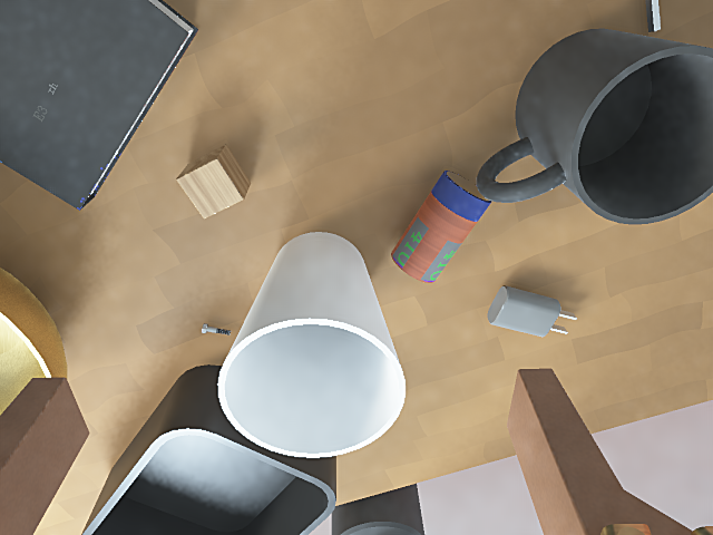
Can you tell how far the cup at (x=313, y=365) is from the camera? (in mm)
The distance between the lens and the cup at (x=313, y=365) is 308 mm.

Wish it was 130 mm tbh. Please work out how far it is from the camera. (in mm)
The depth of the cup at (x=313, y=365) is 308 mm.

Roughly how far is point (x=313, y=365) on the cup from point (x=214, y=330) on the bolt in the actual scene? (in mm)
The 3D distance between point (x=313, y=365) on the cup and point (x=214, y=330) on the bolt comes to 87 mm.

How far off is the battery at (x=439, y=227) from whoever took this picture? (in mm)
Measured from the camera, the battery at (x=439, y=227) is 288 mm away.

